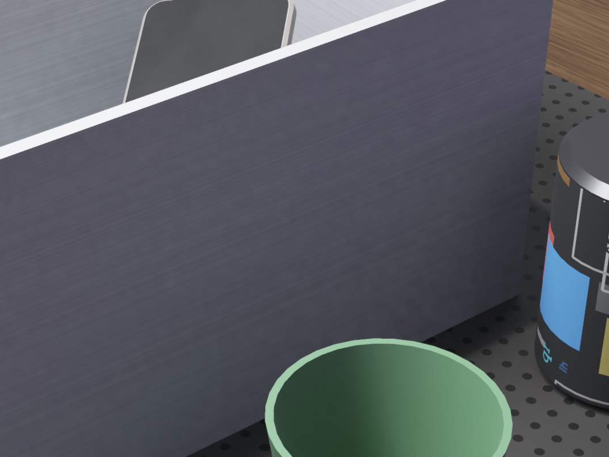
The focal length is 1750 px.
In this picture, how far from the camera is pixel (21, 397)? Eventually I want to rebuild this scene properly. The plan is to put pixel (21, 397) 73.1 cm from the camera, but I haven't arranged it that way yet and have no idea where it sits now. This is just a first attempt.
63.9 cm
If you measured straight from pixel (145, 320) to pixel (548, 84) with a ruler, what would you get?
38.2 cm
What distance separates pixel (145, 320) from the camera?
66.1 cm
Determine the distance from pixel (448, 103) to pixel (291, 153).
8 cm
